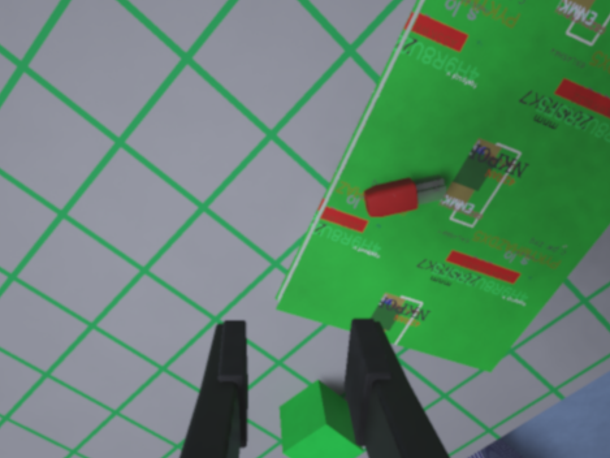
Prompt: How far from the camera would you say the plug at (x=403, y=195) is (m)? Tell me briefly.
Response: The depth of the plug at (x=403, y=195) is 0.239 metres.

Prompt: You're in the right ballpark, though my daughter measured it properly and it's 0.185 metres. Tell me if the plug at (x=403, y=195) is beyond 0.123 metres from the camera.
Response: Yes

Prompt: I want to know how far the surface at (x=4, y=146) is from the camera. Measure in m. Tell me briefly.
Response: Relative to the camera, the surface at (x=4, y=146) sits at a depth of 0.176 metres.

